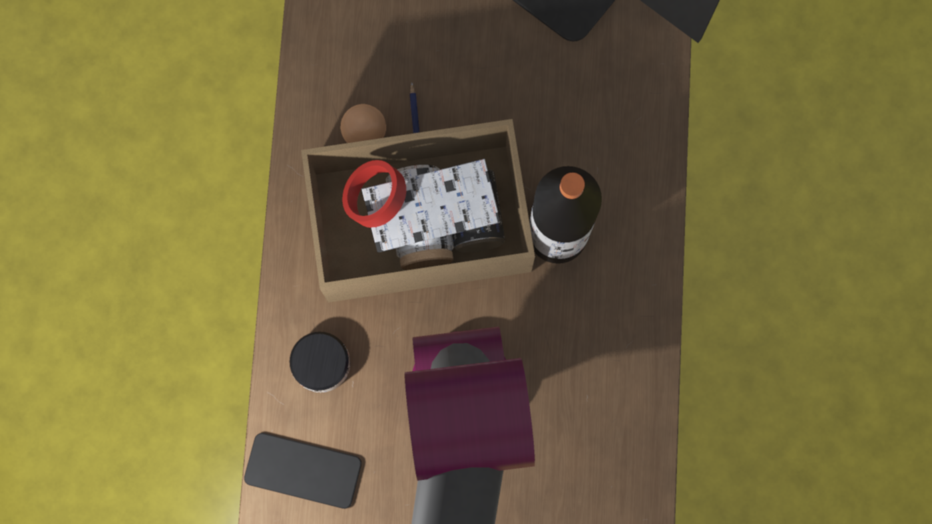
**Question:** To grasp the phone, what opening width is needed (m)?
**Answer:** 0.08

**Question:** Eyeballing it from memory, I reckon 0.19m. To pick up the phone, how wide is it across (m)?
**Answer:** 0.08

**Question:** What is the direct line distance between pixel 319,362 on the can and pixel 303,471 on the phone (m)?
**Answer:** 0.16

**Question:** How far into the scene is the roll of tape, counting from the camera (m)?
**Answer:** 2.02

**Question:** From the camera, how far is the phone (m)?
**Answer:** 2.03

